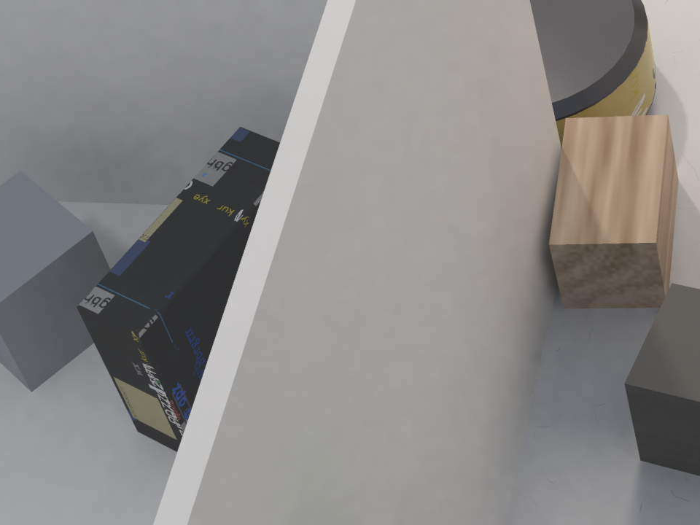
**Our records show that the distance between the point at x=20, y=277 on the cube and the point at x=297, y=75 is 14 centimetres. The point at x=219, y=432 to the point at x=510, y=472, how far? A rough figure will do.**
31 centimetres

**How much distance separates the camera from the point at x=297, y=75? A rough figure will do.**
90 centimetres

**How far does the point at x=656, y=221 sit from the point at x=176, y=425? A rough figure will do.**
21 centimetres

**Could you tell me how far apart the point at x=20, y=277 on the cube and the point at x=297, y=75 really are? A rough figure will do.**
14 centimetres

